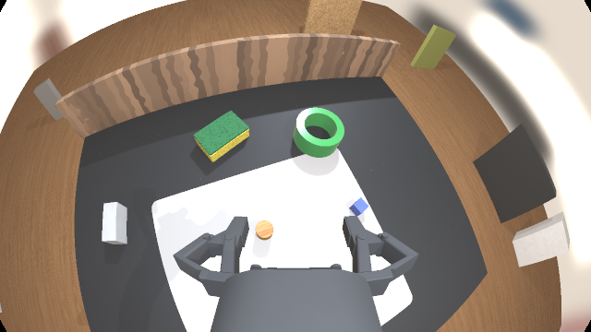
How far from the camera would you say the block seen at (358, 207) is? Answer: ~40.1 centimetres.
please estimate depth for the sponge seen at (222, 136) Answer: ~42.1 centimetres.
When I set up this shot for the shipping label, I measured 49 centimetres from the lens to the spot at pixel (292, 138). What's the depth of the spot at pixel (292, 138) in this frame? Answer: 49 centimetres.
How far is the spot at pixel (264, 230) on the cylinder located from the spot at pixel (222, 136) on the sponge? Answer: ~21.9 centimetres.
